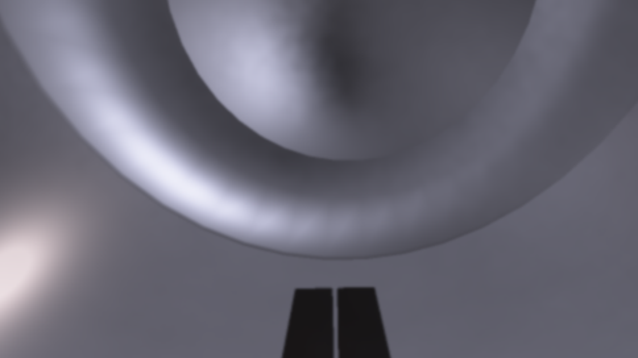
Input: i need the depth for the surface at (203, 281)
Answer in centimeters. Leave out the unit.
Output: 22.8
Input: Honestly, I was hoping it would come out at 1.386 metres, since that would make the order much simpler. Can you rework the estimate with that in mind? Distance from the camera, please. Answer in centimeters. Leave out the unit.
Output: 22.8
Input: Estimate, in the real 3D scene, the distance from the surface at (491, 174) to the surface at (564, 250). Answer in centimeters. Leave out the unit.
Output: 9.9
